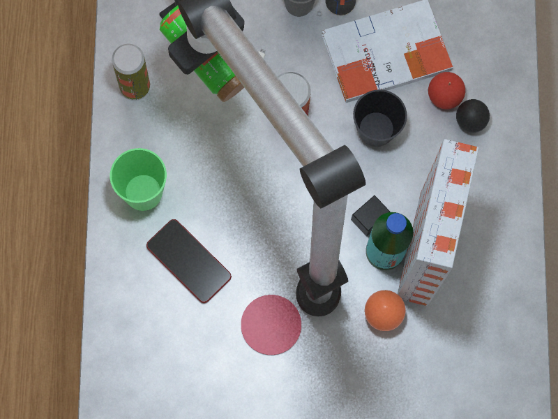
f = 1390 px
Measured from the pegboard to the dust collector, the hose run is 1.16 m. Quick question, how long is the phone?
Approximately 0.14 m.
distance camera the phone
2.31 m.
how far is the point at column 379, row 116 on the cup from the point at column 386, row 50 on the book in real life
Looks like 0.12 m.
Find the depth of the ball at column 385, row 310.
About 2.23 m from the camera.
